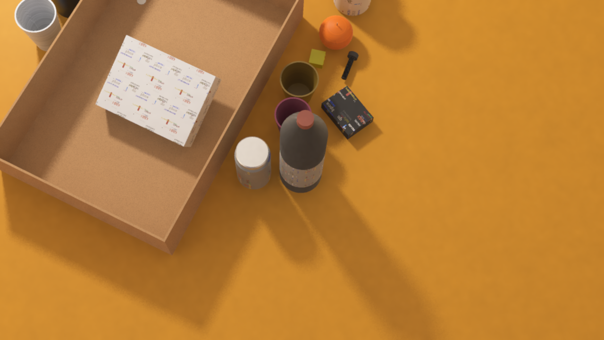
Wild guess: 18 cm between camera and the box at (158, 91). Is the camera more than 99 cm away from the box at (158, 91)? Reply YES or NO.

YES

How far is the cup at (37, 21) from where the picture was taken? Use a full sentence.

The cup at (37, 21) is at a depth of 180 cm.

